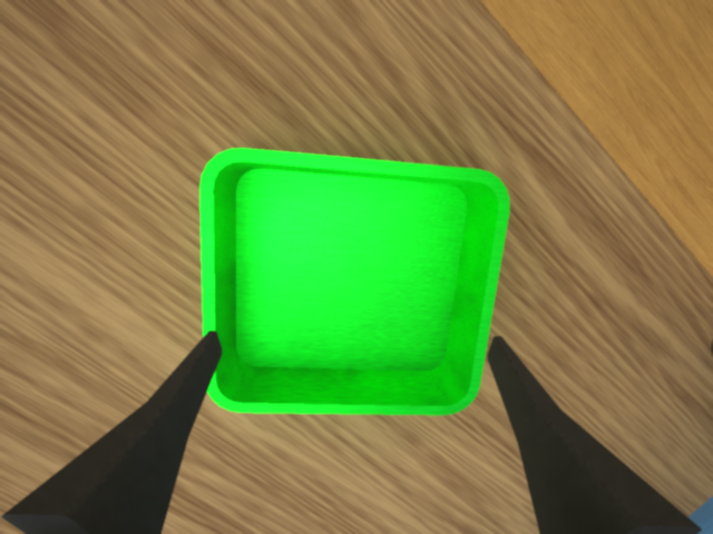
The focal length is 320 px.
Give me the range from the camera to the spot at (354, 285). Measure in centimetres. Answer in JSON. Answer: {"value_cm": 27.5}
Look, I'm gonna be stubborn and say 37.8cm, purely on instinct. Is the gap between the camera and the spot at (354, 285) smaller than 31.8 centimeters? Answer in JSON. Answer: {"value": true}
